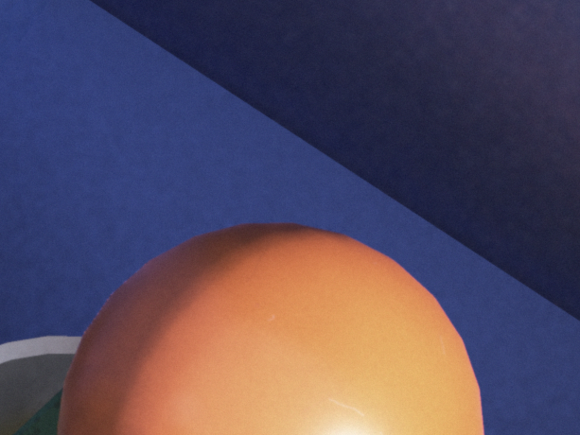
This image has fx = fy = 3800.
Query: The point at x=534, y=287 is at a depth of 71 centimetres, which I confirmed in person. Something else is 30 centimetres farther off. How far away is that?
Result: It works out to 101 centimetres.
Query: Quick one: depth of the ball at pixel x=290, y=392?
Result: 56.1 centimetres.
